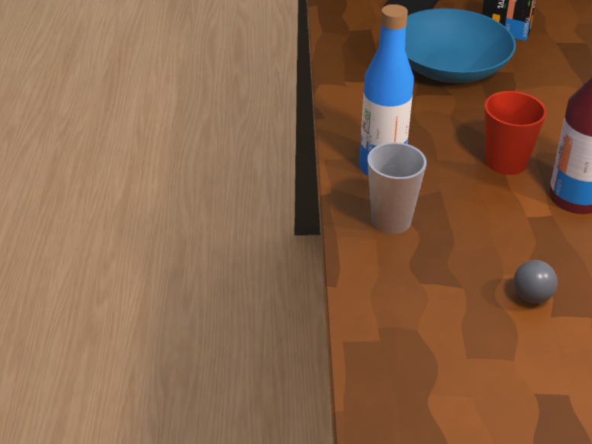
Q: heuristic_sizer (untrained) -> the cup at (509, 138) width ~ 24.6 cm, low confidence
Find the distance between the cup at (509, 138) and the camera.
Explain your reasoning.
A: True span ~ 6.5 cm
Edge pixels: (485, 133), (538, 133)
Span in the image = 538 - 485 = 53 px
Focal length ~ 960 px
Depth = focal length * true span / span in the image = 960 * 6.5 / 53 = 117.7 cm
